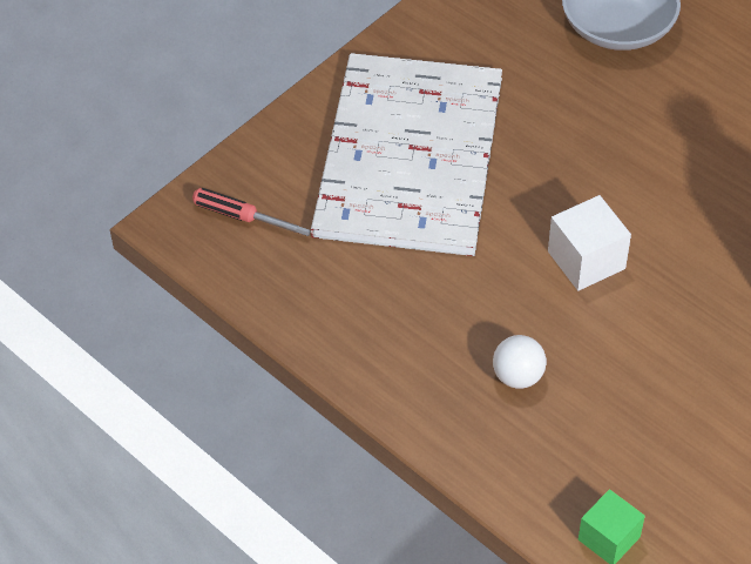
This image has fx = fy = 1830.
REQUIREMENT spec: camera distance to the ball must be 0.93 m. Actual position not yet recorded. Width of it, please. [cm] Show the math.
Distance ≈ 136.0 cm
Endpoints: (493, 361), (545, 361)
Size in the image = 545 - 493 = 52 px
Actual size = distance * size in the image / focal length = 136.0 * 52 / 1830 = 3.9 cm
